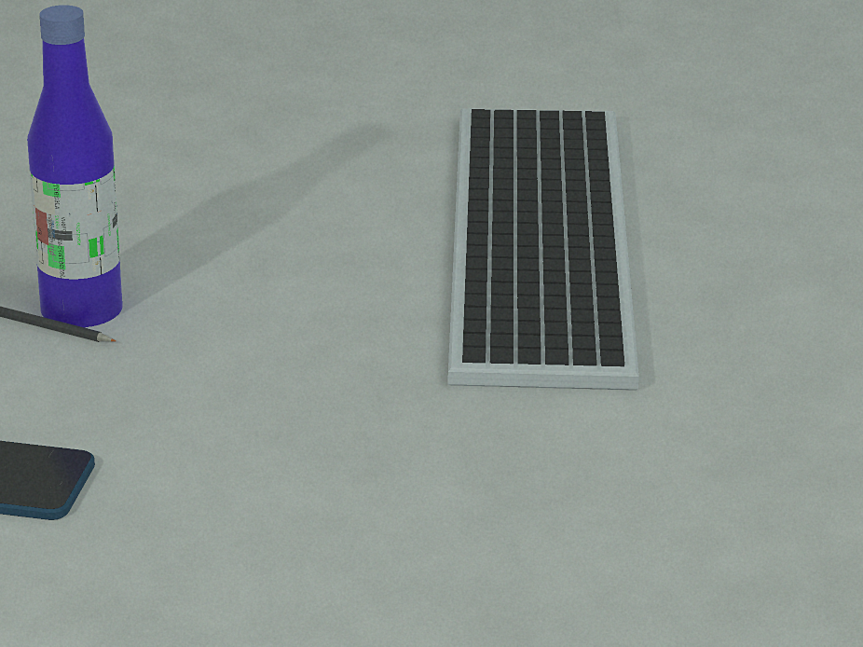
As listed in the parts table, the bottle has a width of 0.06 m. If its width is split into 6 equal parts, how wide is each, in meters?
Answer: It works out to 0.01 m.
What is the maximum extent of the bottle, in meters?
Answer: 0.24 m end to end.
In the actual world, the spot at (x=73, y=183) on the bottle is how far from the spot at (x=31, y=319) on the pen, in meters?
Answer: I get 0.12 m.
